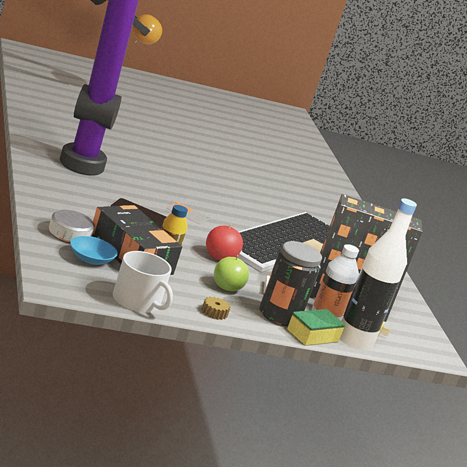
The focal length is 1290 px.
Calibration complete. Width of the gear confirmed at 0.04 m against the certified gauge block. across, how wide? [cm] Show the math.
Physical span ≈ 4.0 cm (as stated)
Answer: 4.0 cm
